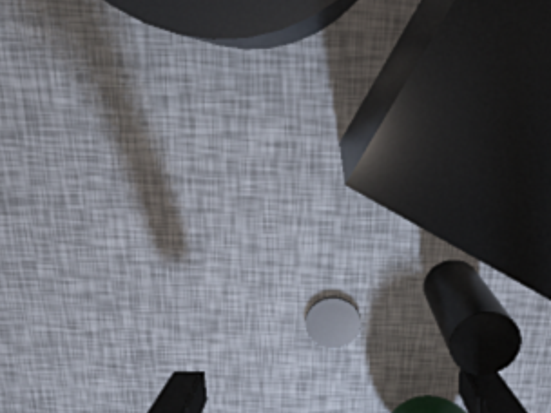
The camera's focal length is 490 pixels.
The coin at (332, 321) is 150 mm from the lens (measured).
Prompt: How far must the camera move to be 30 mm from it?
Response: 120 mm.

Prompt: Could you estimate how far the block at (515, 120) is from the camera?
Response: 78 mm.

